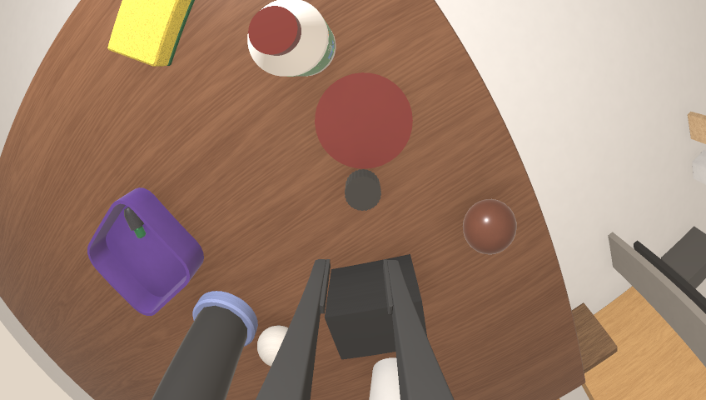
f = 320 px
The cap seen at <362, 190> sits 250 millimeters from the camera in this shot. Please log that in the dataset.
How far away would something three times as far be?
750 millimeters
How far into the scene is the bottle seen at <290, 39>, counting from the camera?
approximately 139 millimeters
